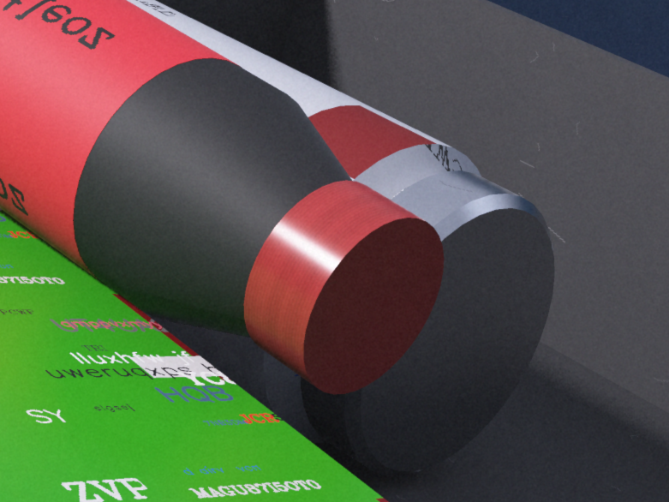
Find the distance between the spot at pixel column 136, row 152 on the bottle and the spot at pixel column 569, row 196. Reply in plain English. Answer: 196 mm or so.
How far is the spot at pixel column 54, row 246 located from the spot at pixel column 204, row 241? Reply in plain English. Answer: I get 39 mm.
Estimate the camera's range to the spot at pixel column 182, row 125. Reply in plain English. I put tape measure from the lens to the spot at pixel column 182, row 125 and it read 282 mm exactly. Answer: 282 mm, as you mentioned.
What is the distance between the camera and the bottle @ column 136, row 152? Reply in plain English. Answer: Depth: 283 mm.
